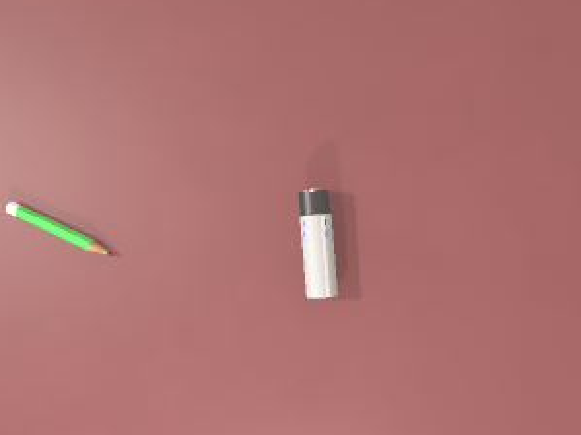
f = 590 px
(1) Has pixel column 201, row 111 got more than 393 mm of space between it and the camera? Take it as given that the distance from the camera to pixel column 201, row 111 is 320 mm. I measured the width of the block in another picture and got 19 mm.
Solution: No.
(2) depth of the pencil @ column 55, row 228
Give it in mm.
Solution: 329
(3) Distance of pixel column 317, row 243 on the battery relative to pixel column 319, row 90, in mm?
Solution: 78
